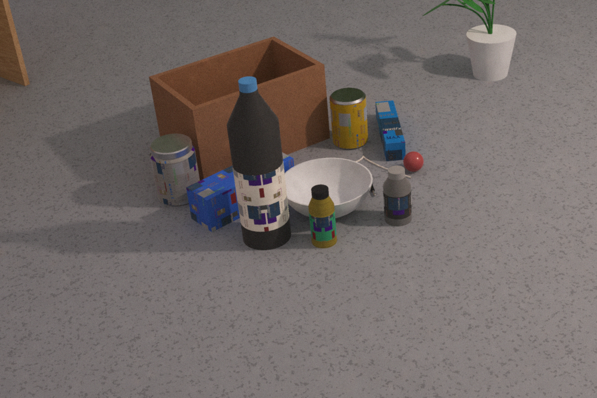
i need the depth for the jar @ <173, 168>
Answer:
1.79 m
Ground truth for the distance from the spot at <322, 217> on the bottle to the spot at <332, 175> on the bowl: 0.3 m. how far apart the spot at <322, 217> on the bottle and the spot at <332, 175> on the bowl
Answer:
0.3 m
